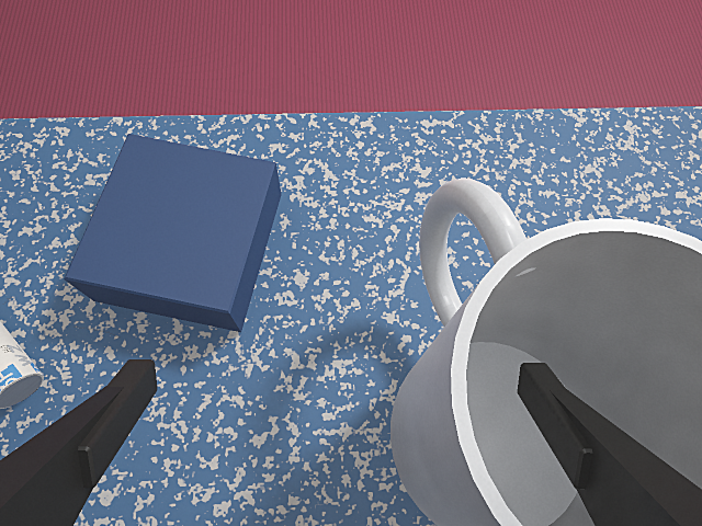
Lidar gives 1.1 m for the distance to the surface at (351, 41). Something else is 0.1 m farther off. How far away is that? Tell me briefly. Going by the figure you gave, it's 1.2 m.
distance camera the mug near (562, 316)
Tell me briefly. Depth: 0.17 m.
